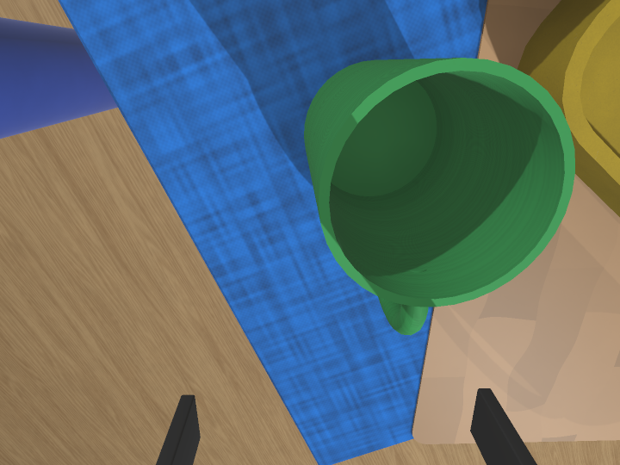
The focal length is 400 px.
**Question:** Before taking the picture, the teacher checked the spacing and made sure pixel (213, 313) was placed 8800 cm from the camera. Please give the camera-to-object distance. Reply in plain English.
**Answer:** Roughly 119.8 cm. The 8800 cm figure must have the wrong number or unit.

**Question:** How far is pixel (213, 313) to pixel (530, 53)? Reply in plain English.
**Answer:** They're about 112.5 cm apart.

